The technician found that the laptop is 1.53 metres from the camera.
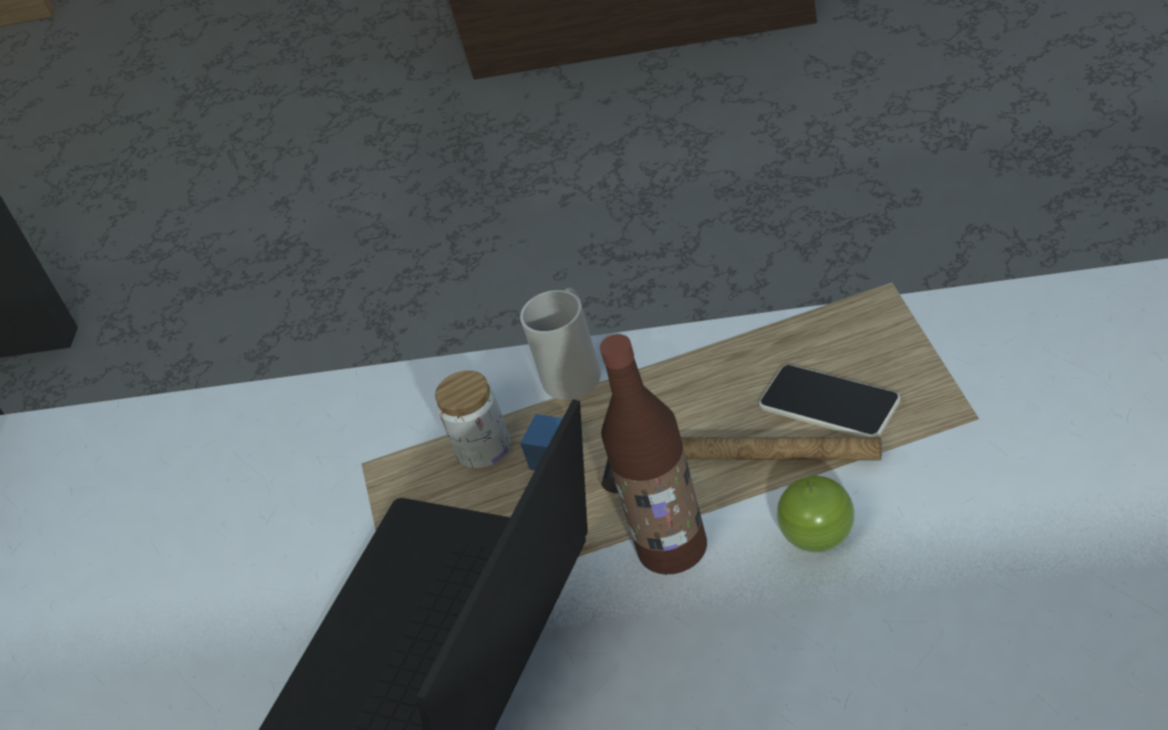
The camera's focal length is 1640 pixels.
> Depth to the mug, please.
That's 1.64 metres.
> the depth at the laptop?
1.53 metres.
